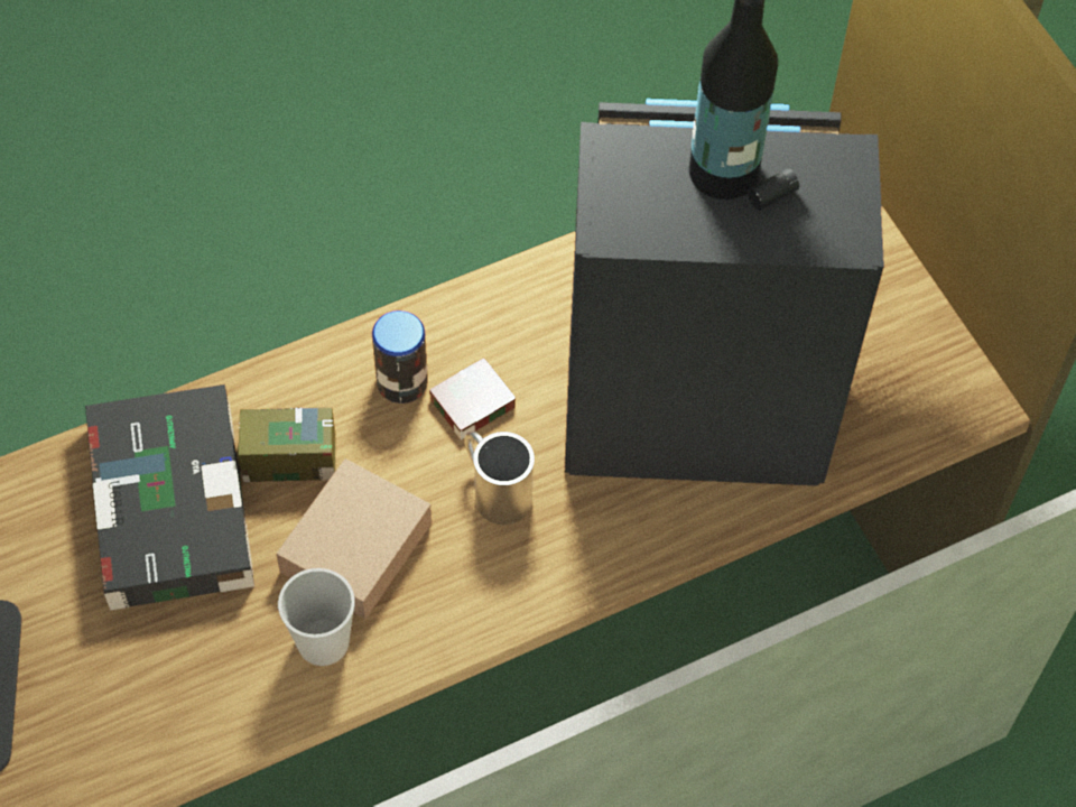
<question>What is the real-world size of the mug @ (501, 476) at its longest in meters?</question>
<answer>About 0.12m, I think.</answer>
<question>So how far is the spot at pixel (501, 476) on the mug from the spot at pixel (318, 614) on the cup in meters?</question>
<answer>Roughly 0.29m in a straight line.</answer>
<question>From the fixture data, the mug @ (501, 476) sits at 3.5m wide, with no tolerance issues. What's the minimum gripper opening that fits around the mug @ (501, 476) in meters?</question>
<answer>About 0.07m, going by the photo. Is 3.5m a typo?</answer>
